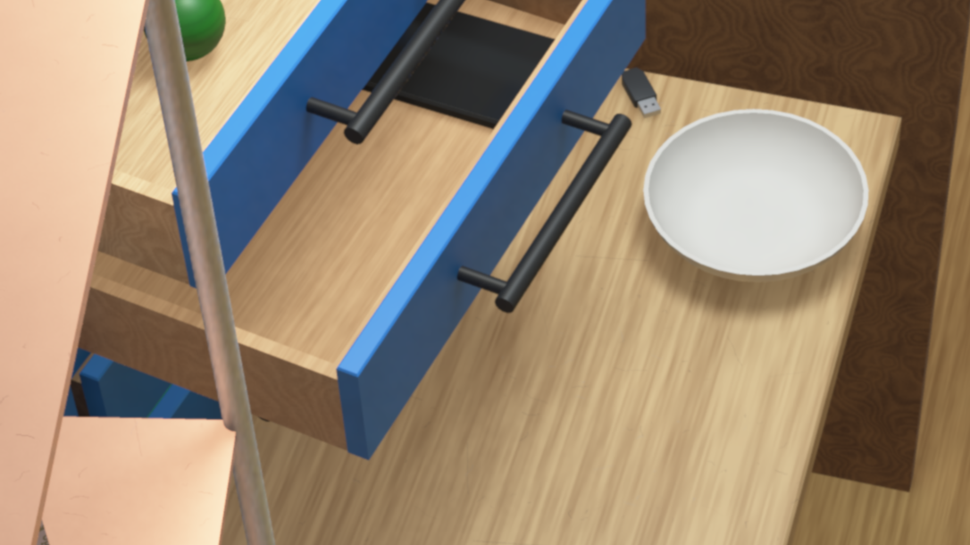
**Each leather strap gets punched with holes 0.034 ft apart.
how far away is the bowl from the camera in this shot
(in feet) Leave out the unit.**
5.6

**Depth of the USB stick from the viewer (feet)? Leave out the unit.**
5.8

